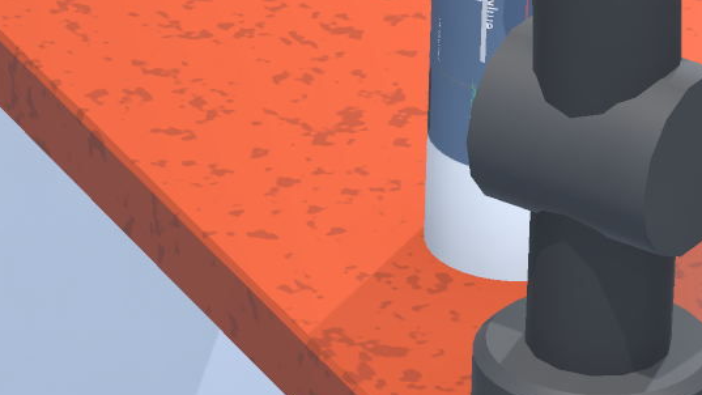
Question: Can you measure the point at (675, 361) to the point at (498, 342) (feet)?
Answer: 0.2

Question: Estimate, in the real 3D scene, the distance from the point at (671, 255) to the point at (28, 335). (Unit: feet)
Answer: 3.5

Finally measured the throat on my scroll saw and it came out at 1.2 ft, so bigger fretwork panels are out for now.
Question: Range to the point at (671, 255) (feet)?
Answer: 7.5

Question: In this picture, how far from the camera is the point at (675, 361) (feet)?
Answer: 7.6

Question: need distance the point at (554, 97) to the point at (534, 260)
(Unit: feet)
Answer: 0.2

